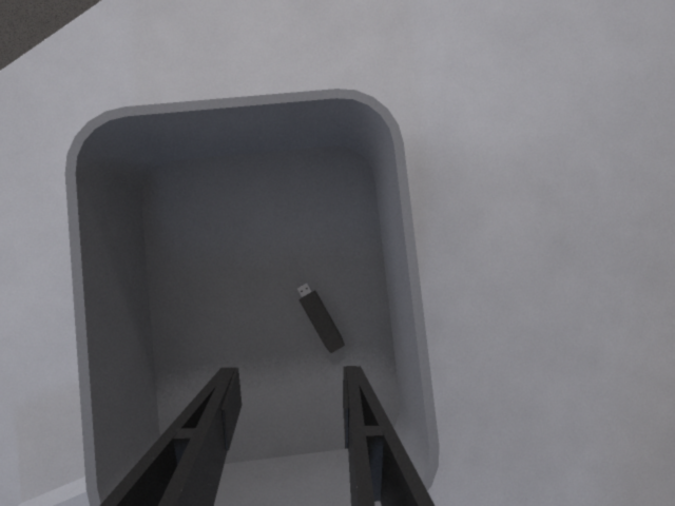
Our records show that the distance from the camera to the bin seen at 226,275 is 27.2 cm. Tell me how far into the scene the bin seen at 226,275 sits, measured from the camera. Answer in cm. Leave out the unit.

27.2

